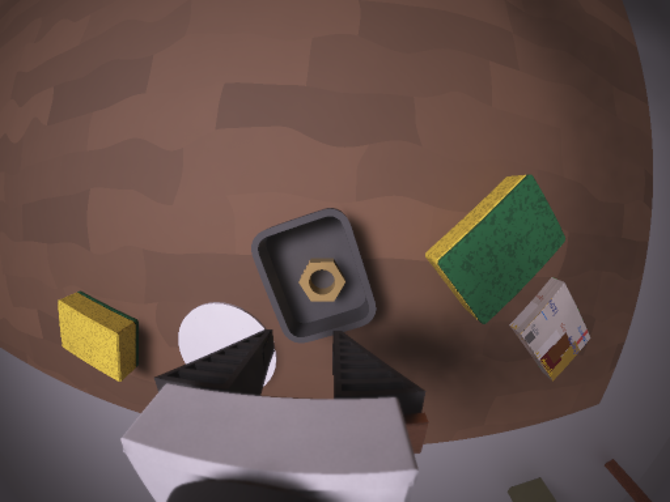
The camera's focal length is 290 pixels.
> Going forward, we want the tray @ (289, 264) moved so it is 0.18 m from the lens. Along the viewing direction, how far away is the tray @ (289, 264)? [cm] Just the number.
24.5
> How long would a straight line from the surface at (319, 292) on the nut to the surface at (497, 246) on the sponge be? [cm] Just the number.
14.9
